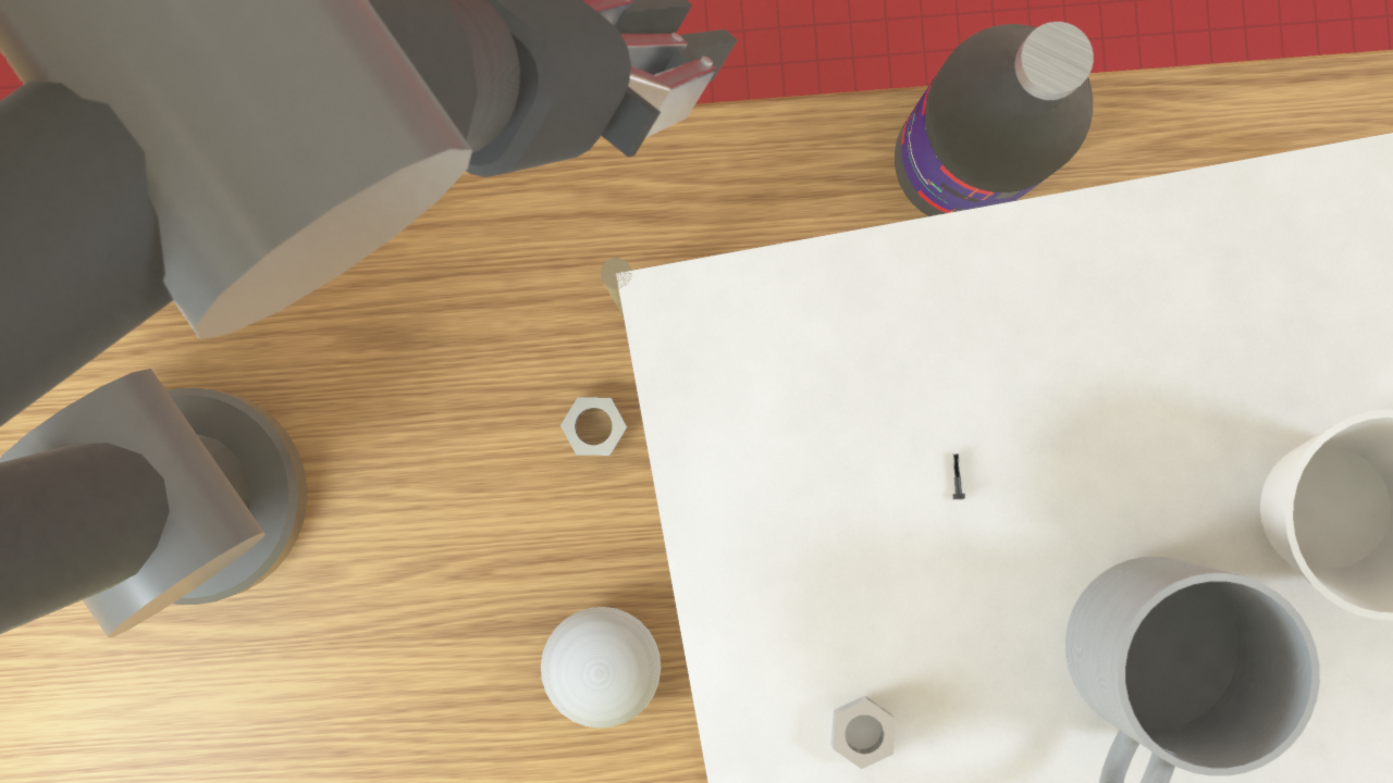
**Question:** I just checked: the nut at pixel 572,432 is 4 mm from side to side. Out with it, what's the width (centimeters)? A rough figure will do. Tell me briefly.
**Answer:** Roughly 4 centimetres. The 4 mm figure must have the wrong number or unit.

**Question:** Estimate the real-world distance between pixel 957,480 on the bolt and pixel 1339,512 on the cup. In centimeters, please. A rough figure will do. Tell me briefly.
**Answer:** Just about 16 centimetres.

